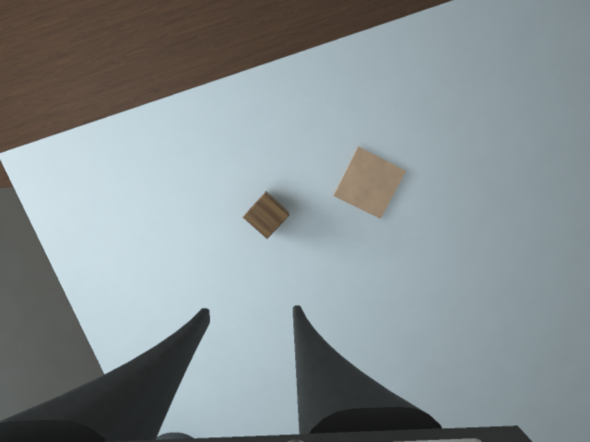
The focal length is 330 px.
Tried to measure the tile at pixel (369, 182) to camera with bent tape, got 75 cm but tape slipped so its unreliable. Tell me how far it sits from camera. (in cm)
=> 43 cm
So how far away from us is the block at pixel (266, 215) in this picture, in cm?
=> 40 cm
